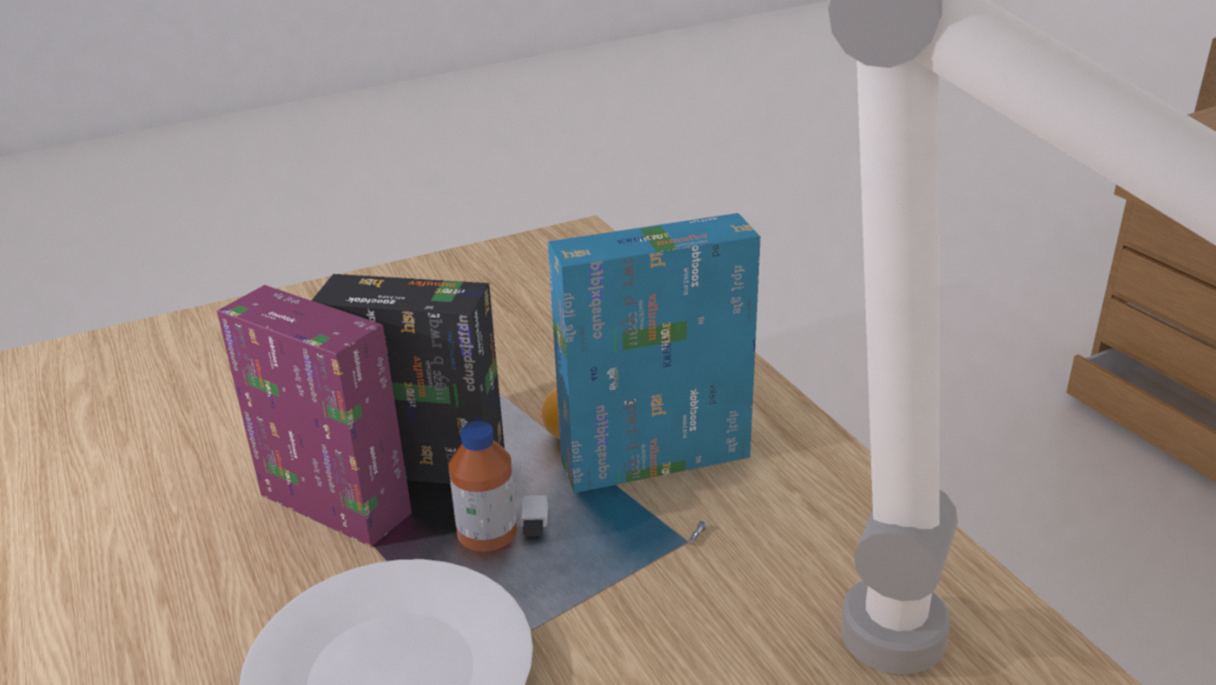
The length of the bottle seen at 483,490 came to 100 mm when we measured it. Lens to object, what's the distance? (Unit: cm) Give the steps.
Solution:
Real size: about 10.0 cm (as stated)
Opposite edges: (475, 421), (488, 550)
Size in pixels = sqrt((488 - 475)^2 + (550 - 421)^2) = 130 px
Focal length: about 1120 px
Distance from the camera = focal length * real size / size in pixels = 1120 * 10.0 / 130 = 86.2 cm
